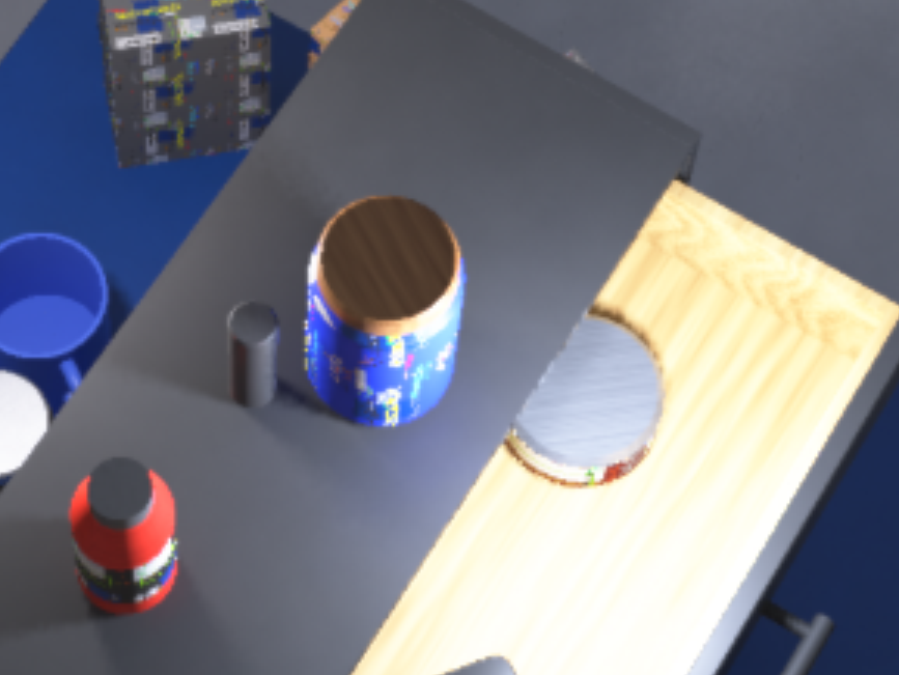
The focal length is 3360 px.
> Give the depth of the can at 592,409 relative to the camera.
1.71 metres.
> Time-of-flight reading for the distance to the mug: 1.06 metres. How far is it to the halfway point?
0.53 metres.
